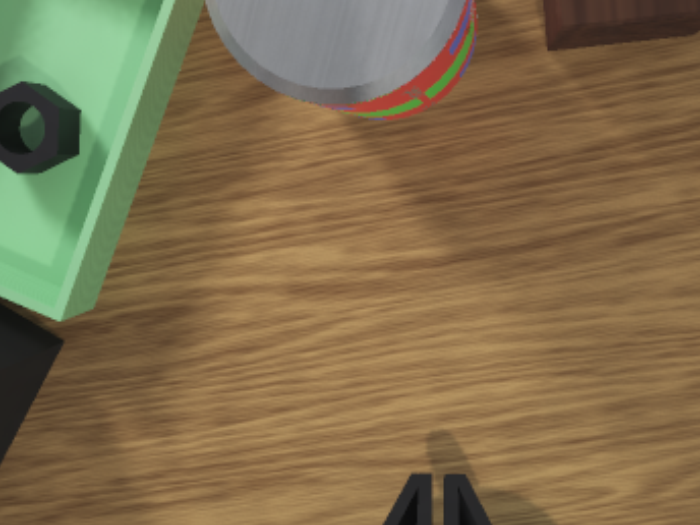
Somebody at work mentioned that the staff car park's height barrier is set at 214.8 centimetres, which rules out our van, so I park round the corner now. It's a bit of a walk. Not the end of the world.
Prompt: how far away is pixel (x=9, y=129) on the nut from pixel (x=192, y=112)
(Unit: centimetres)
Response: About 7.5 centimetres.

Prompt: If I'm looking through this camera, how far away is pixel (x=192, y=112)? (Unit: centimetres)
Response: About 33.6 centimetres.

